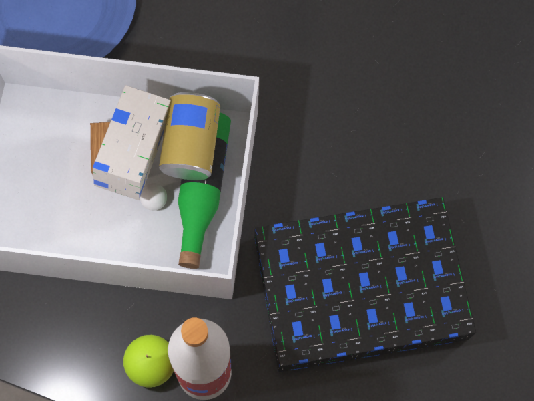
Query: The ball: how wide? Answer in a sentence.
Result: For the ball, the width is 0.036 metres.
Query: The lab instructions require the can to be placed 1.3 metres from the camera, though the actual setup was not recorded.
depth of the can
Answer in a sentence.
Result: The z-distance from the camera to the can is 1.348 metres.
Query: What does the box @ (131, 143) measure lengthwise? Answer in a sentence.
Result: The overall length of the box @ (131, 143) works out to 0.148 metres.
